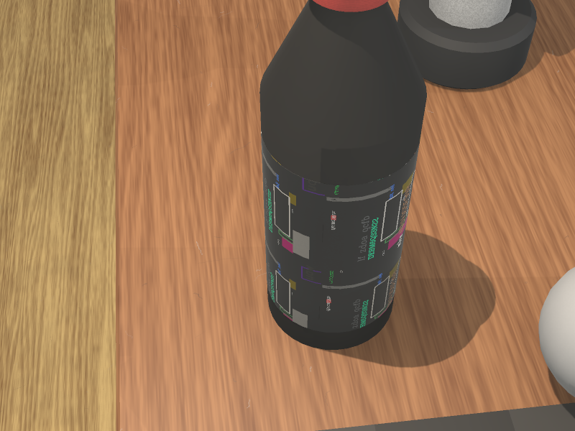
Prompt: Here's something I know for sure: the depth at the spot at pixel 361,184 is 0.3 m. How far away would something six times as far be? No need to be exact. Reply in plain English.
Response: That would be 1.8 m.

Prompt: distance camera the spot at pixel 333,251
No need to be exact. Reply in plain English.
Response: Depth: 0.33 m.

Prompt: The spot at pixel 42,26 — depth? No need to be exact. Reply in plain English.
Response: 2.03 m from the camera.

